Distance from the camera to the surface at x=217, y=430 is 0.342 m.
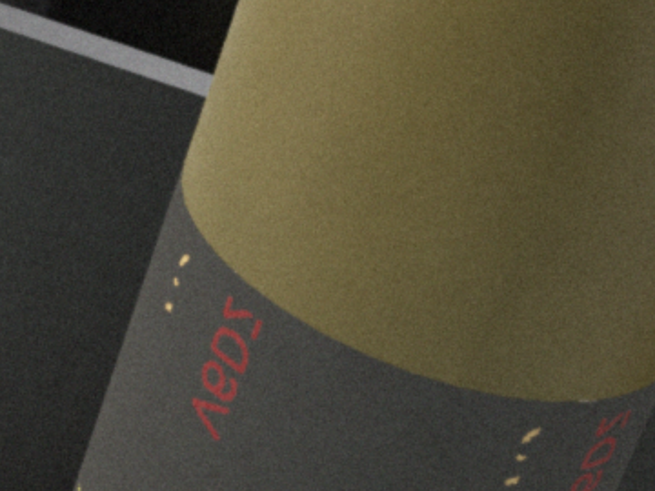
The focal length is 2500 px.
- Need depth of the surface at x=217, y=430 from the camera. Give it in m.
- 0.342 m.
